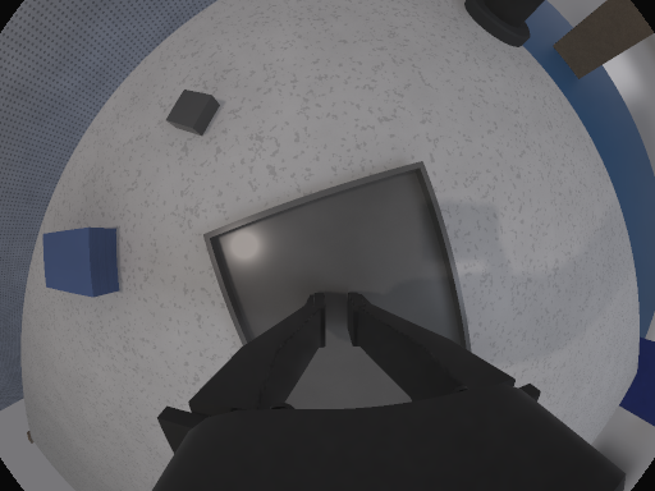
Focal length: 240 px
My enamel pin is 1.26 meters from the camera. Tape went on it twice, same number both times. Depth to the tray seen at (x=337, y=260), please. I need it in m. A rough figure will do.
0.16 meters

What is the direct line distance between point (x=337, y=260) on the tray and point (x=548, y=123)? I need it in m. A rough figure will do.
0.27 meters

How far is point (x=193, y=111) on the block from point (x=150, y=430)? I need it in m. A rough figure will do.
0.32 meters

